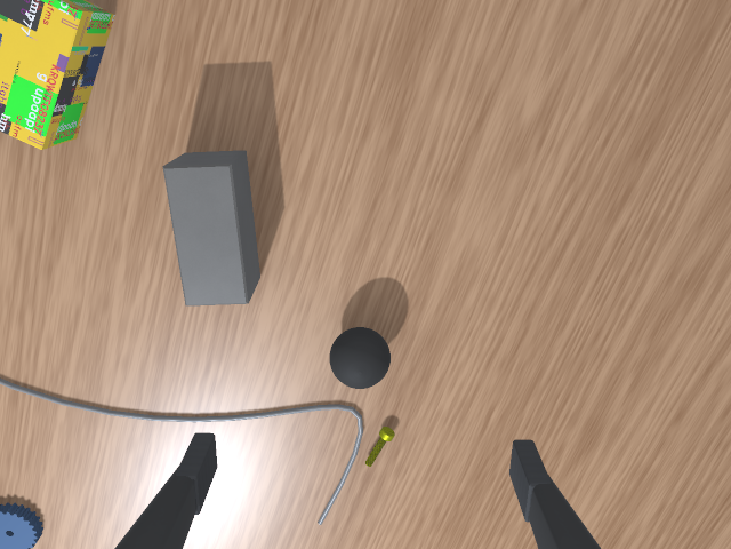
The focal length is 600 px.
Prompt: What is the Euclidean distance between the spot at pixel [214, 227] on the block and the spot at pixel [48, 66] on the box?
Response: 0.12 m.

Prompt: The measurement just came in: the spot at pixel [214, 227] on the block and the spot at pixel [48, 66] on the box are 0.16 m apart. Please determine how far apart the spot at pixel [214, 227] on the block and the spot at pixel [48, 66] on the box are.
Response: 0.16 m.

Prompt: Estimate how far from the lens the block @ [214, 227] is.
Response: 0.47 m.

